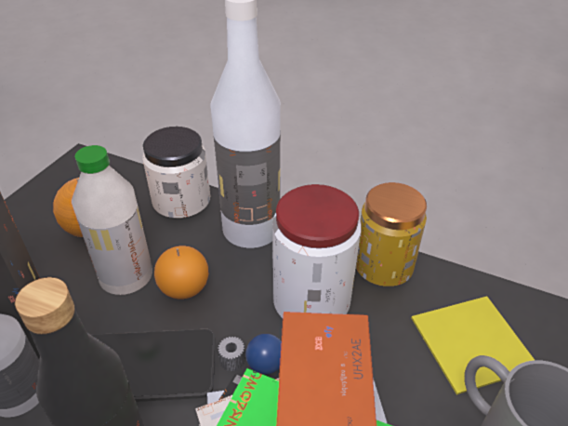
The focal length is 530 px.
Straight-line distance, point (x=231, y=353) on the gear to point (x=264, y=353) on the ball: 4 cm.
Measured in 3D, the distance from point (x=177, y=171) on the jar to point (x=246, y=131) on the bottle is 14 cm.
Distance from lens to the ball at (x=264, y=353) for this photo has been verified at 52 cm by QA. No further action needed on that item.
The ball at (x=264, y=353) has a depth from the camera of 52 cm.
